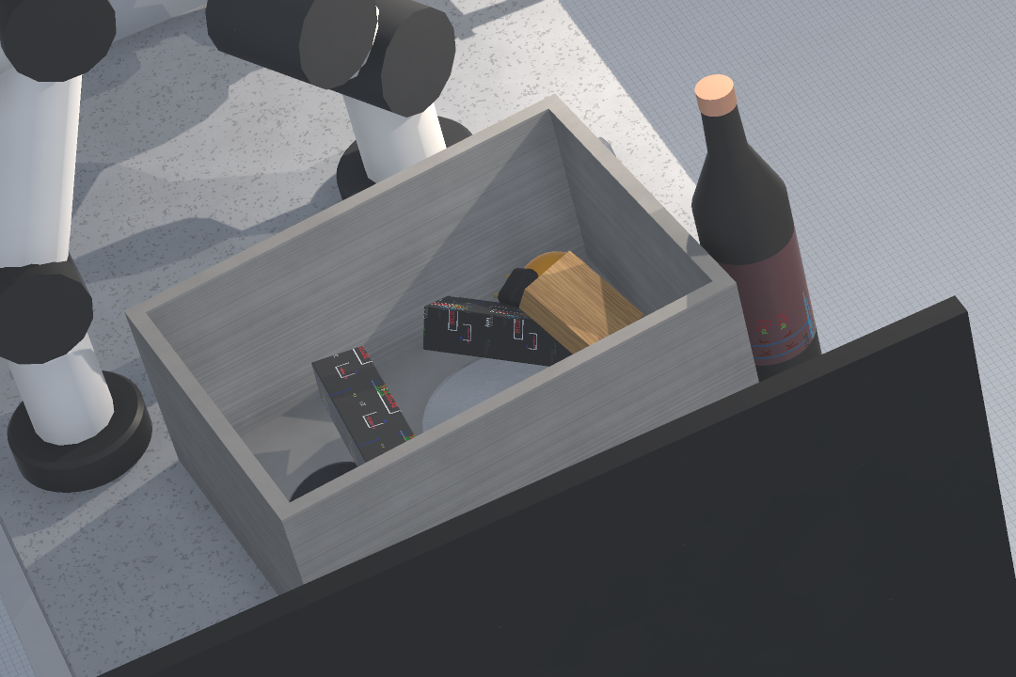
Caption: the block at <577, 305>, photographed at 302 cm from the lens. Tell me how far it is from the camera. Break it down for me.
Depth ≈ 302.0 cm (given)
Answer: 302.0 cm
